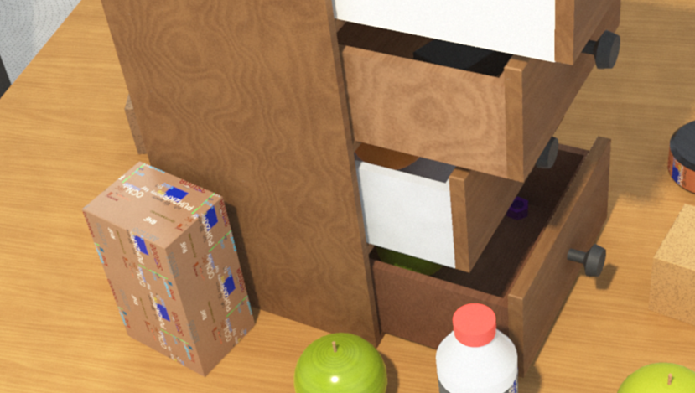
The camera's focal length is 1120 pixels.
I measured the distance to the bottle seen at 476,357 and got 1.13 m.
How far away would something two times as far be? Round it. Going by the figure you gave, it's 2.26 m.
